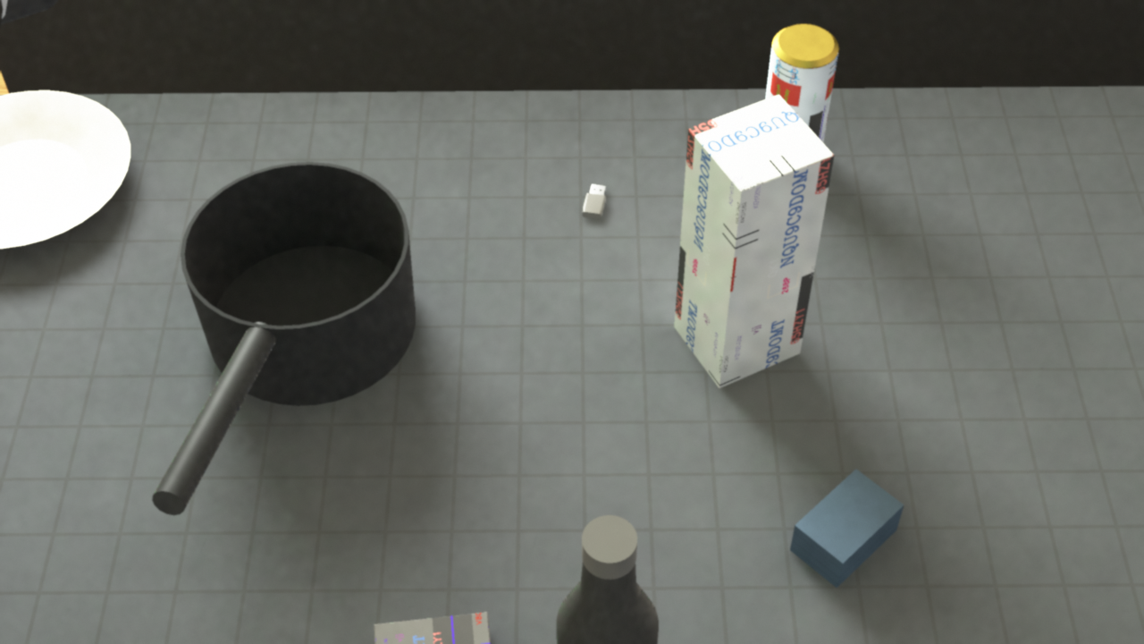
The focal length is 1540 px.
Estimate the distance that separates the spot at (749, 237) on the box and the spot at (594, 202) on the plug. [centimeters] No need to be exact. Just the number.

27

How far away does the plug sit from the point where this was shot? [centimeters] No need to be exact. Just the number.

130

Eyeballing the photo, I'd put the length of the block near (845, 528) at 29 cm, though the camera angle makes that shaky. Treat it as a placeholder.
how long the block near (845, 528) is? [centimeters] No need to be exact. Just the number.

7

